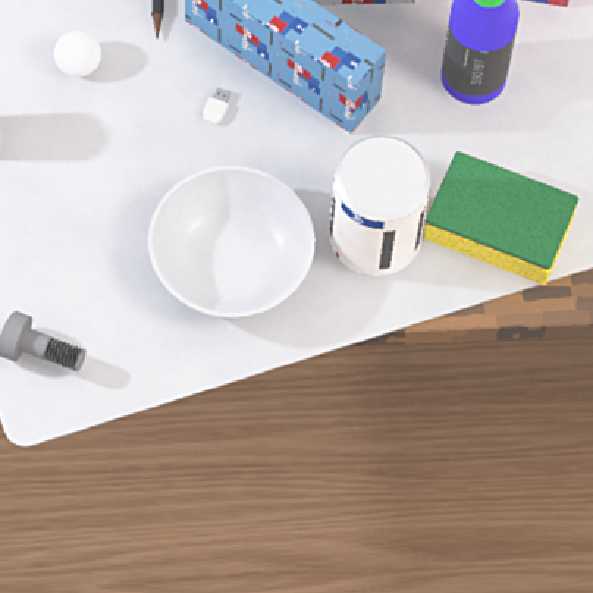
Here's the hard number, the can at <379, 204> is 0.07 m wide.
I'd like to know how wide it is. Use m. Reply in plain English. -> I'll go with the given 0.07 m.
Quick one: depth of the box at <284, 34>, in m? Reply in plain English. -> 2.25 m.
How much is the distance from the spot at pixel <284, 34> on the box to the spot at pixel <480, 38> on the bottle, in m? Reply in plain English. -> 0.15 m
